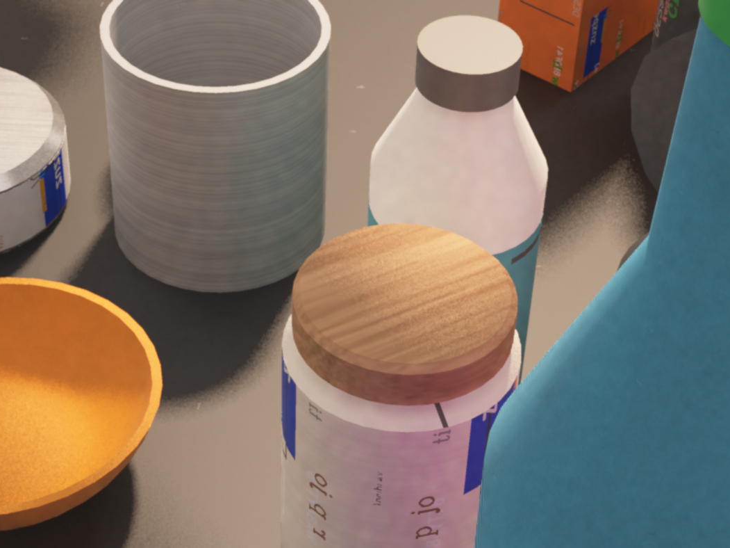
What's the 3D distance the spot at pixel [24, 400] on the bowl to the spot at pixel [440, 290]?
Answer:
7 in
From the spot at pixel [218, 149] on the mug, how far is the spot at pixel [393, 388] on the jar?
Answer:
6.6 in
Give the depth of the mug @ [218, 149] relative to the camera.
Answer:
23.1 in
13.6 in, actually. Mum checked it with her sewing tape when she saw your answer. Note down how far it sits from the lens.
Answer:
13.6 in
